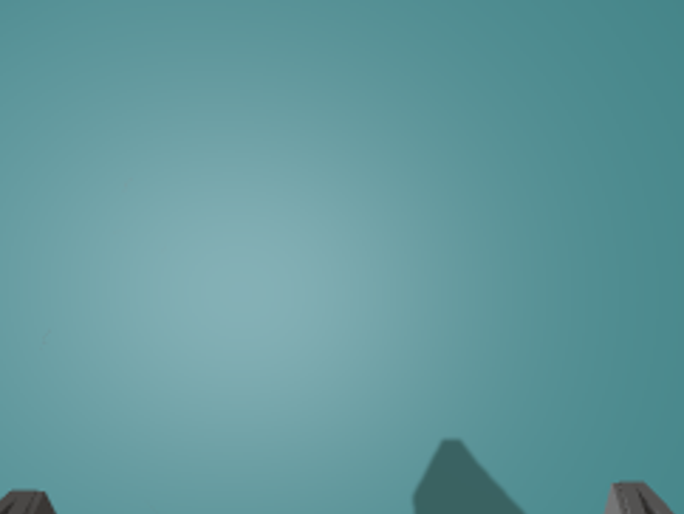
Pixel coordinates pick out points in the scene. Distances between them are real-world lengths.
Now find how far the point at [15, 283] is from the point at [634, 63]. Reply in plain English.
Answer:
roughly 17 cm
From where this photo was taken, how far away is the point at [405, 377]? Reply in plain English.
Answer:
The camera is 17.8 cm from the point at [405, 377].
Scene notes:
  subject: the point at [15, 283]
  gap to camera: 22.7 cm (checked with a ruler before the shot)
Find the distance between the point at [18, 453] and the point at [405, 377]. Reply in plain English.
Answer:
Straight line: 11.7 cm.
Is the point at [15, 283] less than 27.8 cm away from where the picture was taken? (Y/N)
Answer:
Y
